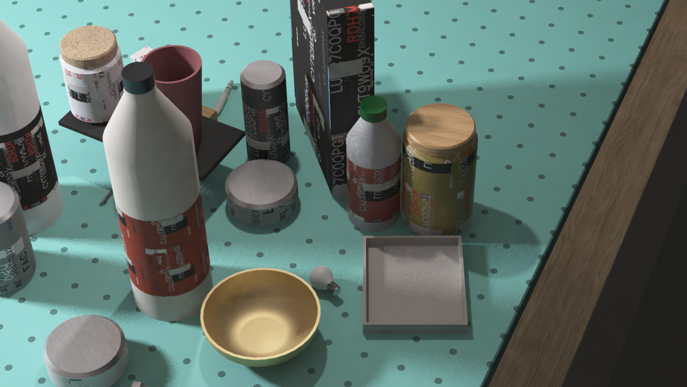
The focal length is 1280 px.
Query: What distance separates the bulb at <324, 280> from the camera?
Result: Estimated at 1.4 metres.
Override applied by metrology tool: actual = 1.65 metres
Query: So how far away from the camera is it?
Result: That's 1.65 metres.
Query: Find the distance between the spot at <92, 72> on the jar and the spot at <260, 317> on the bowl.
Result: 0.41 metres
